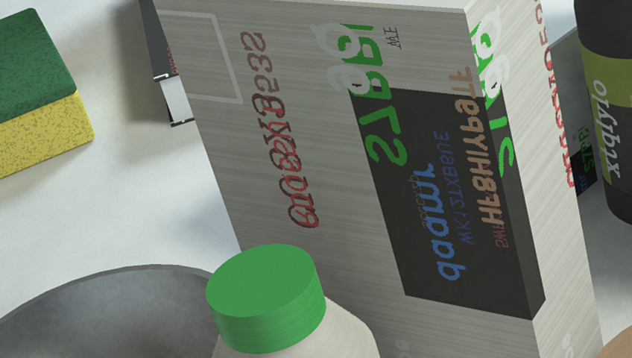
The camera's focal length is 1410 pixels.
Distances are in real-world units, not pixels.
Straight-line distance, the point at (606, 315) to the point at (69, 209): 25 cm.
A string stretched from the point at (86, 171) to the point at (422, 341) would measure 27 cm.
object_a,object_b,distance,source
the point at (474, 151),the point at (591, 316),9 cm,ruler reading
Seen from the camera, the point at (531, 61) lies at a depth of 37 cm.
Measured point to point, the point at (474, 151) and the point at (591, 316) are 9 cm apart.
